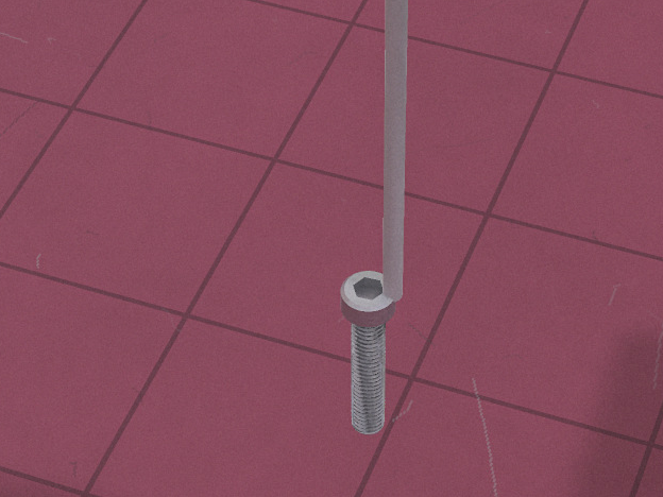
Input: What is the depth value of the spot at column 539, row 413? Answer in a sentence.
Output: The camera is separated from the spot at column 539, row 413 by 489mm.
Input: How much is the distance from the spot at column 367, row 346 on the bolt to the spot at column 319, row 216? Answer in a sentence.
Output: The straight-line distance between the spot at column 367, row 346 on the bolt and the spot at column 319, row 216 is 154mm.
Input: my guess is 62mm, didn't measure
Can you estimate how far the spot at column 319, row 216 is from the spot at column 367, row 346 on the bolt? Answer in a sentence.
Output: The distance from the spot at column 367, row 346 on the bolt to the spot at column 319, row 216 is 154mm.
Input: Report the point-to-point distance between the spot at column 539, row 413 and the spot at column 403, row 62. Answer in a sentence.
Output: The segment joining the spot at column 539, row 413 and the spot at column 403, row 62 has a length of 171mm.
